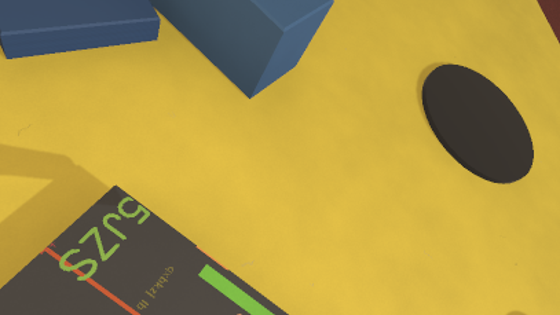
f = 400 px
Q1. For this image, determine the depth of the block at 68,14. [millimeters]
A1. 182

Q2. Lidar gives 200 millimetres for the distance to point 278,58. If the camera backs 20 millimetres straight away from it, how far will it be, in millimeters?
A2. 220

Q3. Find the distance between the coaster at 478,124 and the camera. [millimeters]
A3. 279

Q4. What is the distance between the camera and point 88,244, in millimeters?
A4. 136

